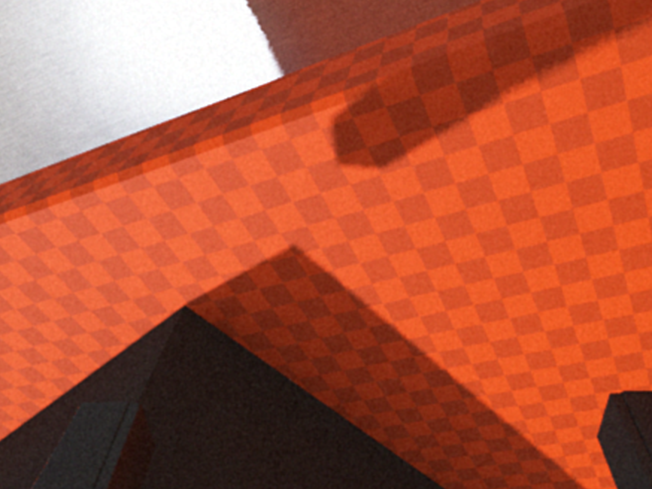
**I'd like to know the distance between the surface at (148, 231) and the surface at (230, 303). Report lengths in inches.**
1.3 inches

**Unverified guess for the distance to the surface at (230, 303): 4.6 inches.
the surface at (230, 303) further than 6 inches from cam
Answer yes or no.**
yes

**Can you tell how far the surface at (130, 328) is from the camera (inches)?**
8 inches

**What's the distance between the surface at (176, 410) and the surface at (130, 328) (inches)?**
1.7 inches

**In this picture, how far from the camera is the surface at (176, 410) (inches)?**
6.7 inches

